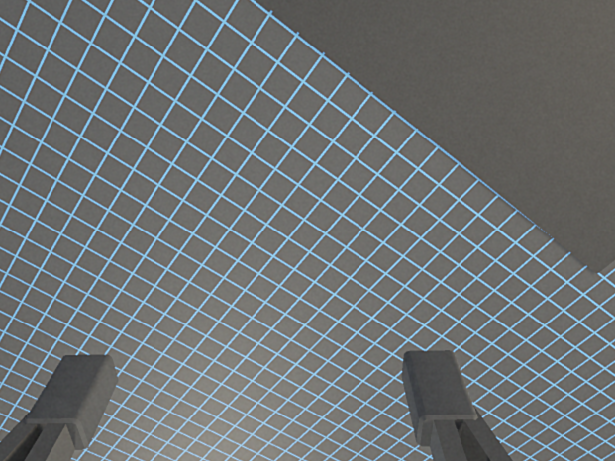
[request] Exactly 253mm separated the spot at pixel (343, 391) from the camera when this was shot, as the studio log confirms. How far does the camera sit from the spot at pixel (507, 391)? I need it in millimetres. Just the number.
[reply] 252
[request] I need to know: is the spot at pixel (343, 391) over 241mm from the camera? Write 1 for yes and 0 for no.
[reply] 1
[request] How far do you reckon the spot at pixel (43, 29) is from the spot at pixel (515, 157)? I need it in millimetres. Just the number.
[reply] 177
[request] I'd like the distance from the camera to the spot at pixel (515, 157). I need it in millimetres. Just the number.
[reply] 191
